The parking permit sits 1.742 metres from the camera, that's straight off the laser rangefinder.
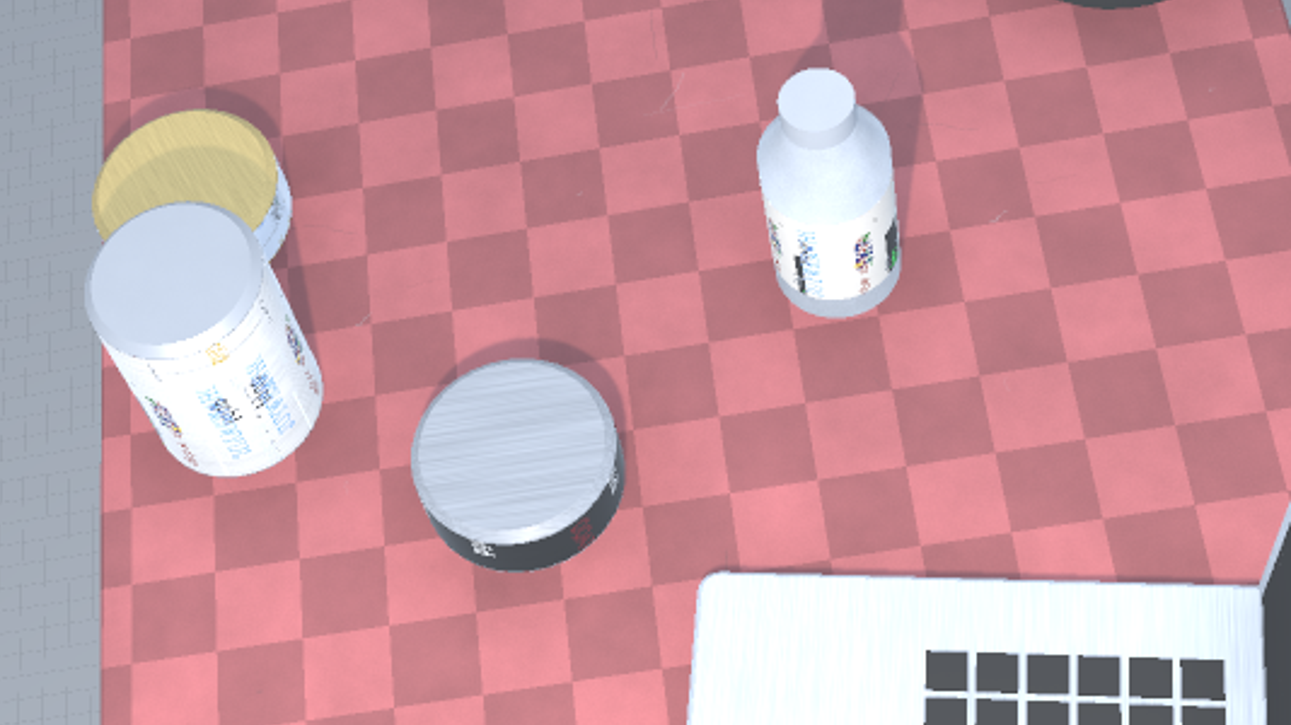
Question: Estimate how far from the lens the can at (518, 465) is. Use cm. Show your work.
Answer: Real size ≈ 8.2 cm
Endpoints: (422, 497), (615, 433)
Size in pixels = √((615 − 422)² + (497 − 433)²) = 203 px
Focal length ≈ 2630 px
Distance from the camera = focal length × real size / size in pixels = 2630 × 8.2 / 203 = 106.2 cm
